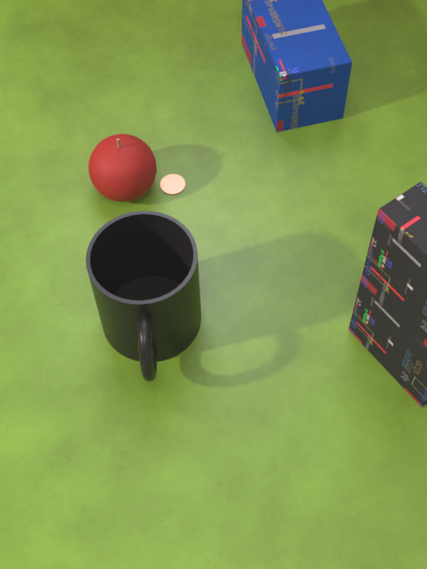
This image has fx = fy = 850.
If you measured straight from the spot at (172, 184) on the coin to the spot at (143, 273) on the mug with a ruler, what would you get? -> Estimated: 10 centimetres.
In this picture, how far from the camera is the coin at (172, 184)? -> That's 78 centimetres.
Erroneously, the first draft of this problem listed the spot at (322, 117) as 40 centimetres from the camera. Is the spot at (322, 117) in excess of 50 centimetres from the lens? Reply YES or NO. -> YES
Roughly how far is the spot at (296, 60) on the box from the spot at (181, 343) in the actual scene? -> My estimate is 28 centimetres.
